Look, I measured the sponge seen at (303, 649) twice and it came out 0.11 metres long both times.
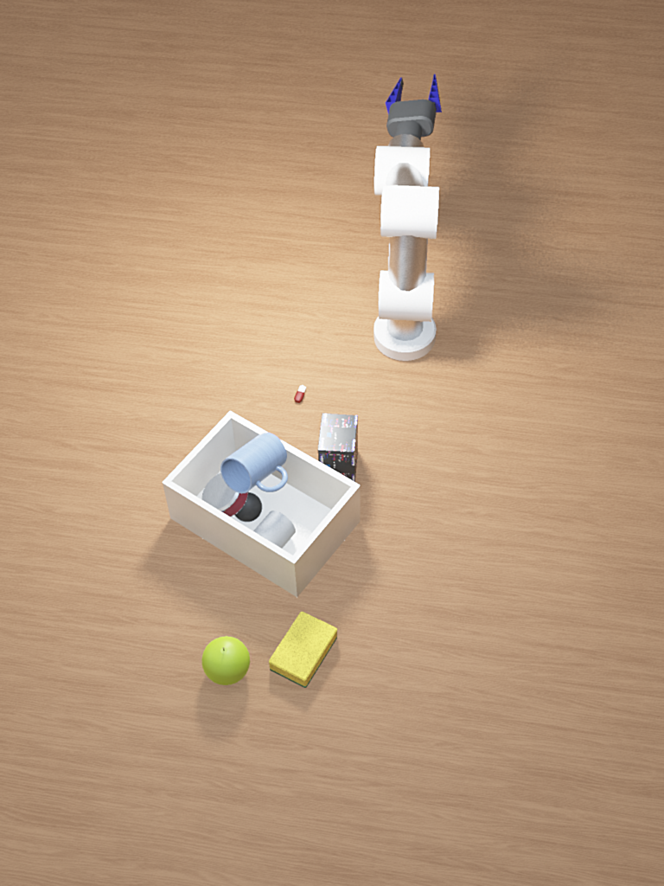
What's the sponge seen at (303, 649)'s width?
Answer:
0.07 metres
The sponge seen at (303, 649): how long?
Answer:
0.11 metres
